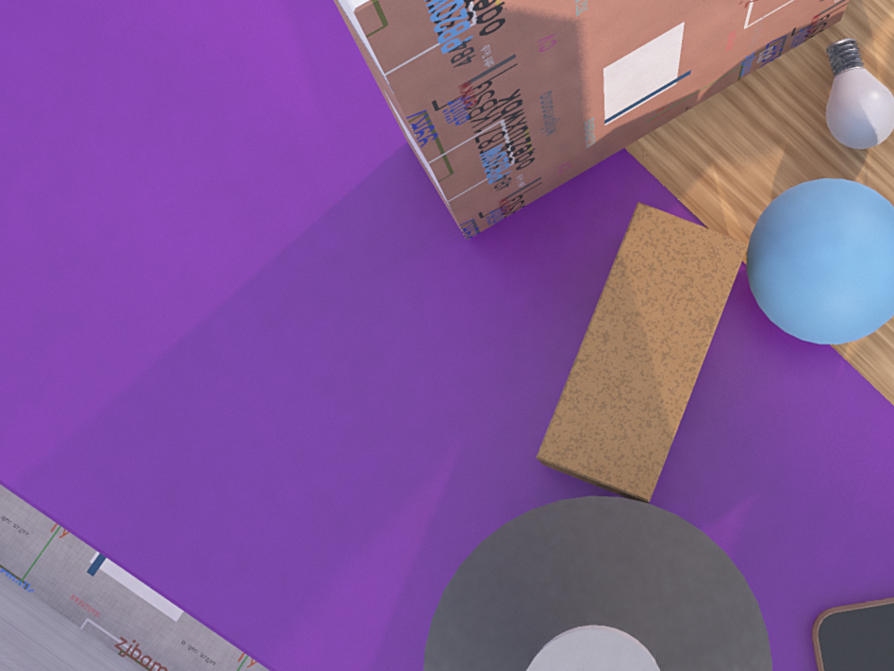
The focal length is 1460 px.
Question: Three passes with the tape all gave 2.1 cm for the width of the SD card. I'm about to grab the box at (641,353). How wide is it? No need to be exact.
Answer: 5 cm

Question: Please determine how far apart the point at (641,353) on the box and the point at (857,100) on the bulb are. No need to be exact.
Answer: 14 cm

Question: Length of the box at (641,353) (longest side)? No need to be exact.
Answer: 11 cm

